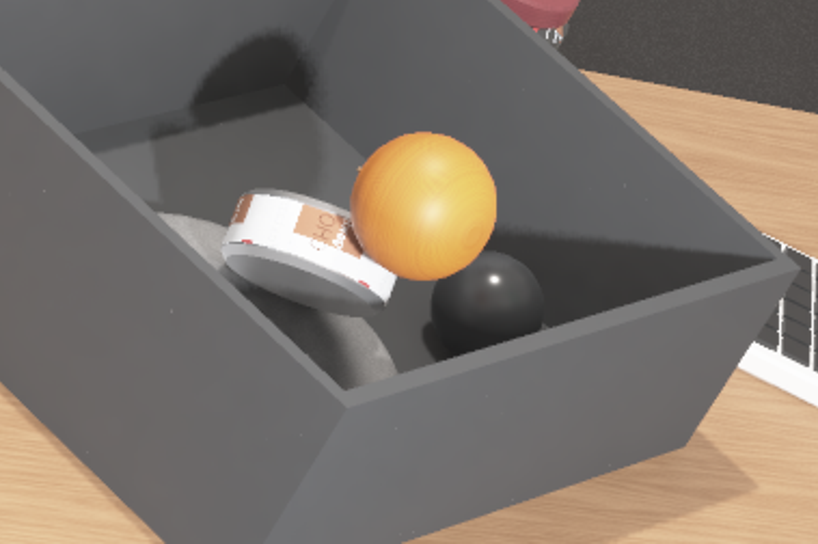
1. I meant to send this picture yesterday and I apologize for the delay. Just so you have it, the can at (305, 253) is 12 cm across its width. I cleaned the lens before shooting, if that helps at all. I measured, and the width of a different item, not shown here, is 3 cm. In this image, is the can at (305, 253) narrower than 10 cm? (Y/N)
N.
